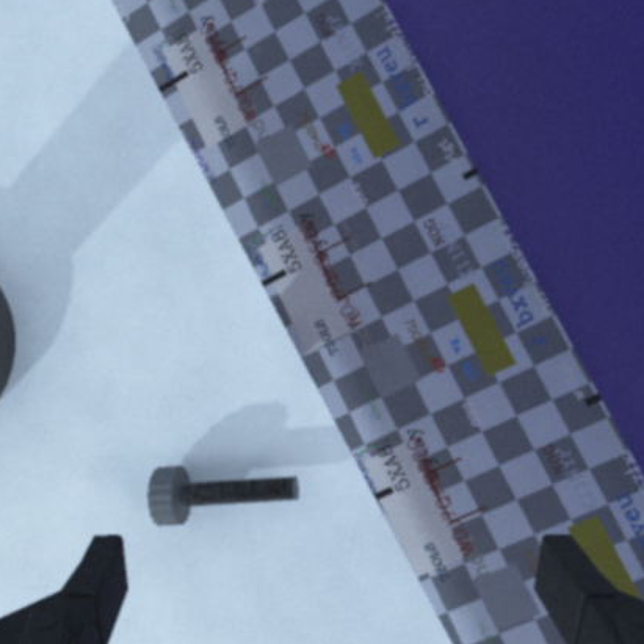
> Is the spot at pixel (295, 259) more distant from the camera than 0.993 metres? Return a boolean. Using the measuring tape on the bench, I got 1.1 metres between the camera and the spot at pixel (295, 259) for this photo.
True
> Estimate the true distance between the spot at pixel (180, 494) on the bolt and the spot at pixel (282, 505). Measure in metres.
0.051 metres
